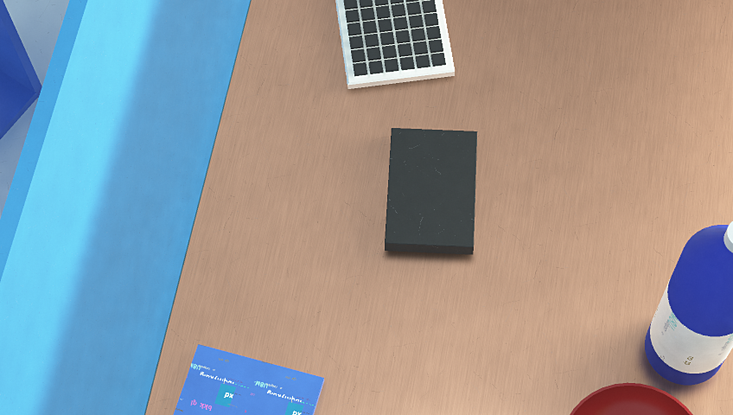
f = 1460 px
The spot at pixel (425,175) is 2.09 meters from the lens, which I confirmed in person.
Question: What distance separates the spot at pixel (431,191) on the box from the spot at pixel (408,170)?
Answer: 0.05 meters

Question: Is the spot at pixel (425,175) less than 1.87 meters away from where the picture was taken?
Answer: Nope

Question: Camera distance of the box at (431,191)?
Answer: 2.08 meters

